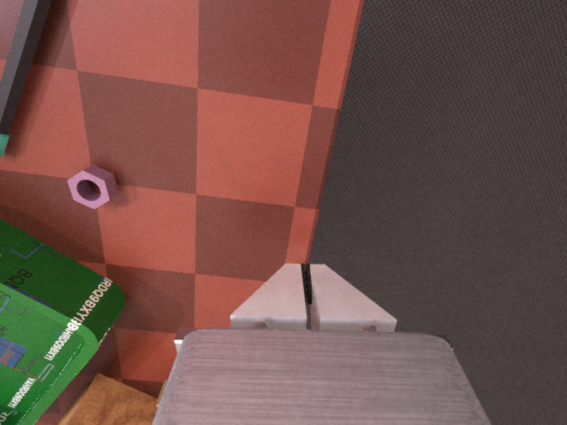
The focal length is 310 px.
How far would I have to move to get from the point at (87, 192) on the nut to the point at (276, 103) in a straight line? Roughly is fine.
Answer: About 9 centimeters.
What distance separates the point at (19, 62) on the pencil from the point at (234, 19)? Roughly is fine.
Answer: Just about 8 centimeters.
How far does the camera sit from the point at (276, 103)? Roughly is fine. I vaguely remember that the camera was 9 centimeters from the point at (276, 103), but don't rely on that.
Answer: Roughly 13 centimeters from the viewpoint.
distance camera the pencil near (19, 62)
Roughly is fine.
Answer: Somewhere near 11 centimeters.
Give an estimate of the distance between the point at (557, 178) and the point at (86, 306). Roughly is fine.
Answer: Roughly 145 centimeters.
